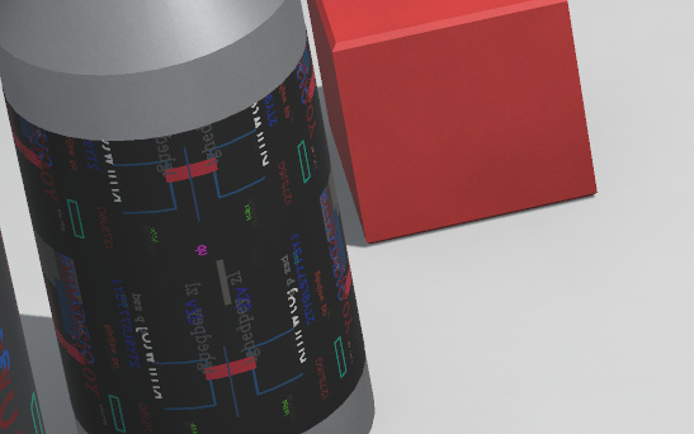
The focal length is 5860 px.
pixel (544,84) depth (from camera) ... 1.39 meters
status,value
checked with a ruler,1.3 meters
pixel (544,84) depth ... 1.3 meters
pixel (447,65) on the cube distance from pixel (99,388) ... 0.12 meters
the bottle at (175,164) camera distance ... 1.19 meters
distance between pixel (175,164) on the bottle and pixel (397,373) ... 0.1 meters
